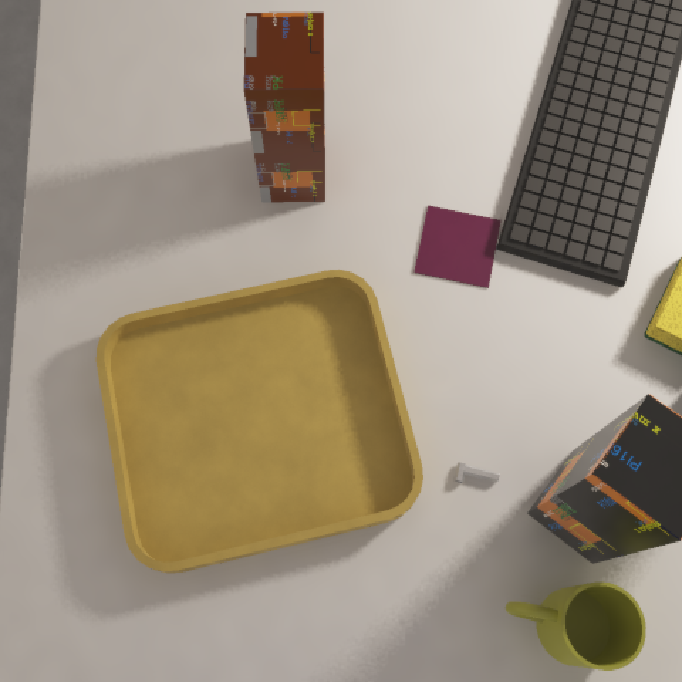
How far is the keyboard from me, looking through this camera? 92.1 cm
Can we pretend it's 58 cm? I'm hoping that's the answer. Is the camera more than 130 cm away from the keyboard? no
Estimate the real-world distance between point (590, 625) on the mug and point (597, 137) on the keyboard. 48.5 cm
